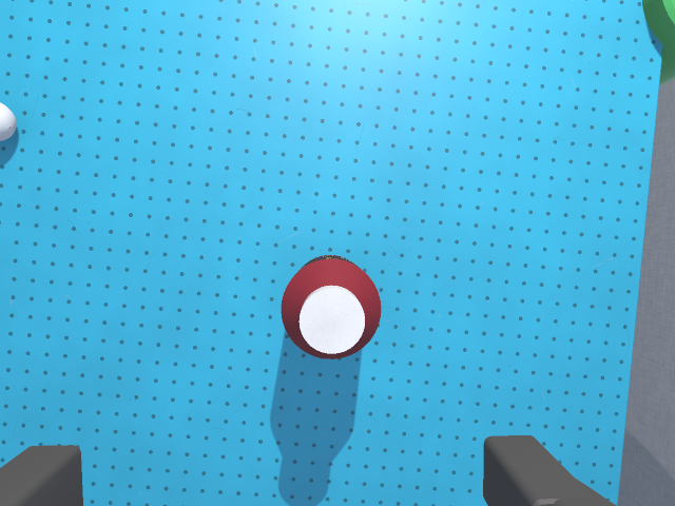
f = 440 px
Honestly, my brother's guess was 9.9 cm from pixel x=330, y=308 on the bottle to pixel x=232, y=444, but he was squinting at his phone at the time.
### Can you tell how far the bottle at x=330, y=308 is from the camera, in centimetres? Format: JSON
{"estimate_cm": 19.9}

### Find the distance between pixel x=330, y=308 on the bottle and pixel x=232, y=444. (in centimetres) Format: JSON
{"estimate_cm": 17.2}

